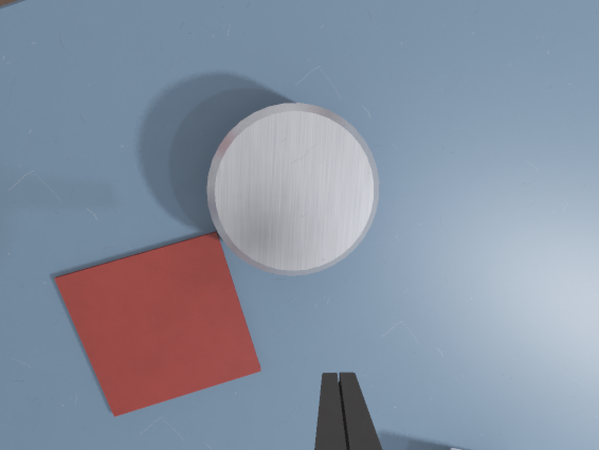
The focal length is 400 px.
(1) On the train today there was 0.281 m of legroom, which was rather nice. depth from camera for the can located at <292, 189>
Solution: about 0.194 m
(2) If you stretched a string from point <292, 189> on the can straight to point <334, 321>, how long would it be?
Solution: about 0.098 m
